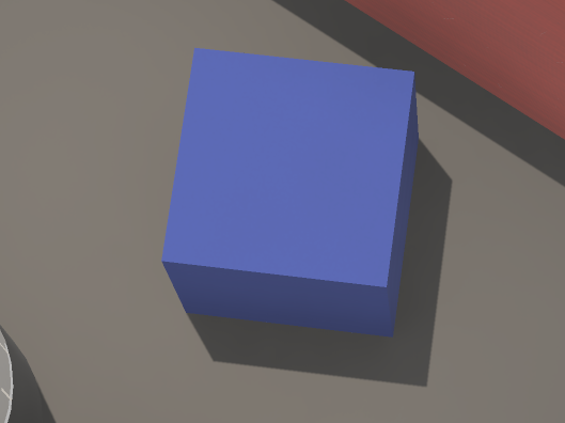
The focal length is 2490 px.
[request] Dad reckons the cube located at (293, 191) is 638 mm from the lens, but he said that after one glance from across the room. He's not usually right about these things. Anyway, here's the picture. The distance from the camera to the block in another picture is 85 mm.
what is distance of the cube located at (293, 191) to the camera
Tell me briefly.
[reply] Depth: 542 mm.
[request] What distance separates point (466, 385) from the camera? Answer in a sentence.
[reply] It's roughly 578 mm from the lens.
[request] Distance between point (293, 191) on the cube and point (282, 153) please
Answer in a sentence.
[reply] It comes to 9 mm.
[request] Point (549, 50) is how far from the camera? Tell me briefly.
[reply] Roughly 542 mm.
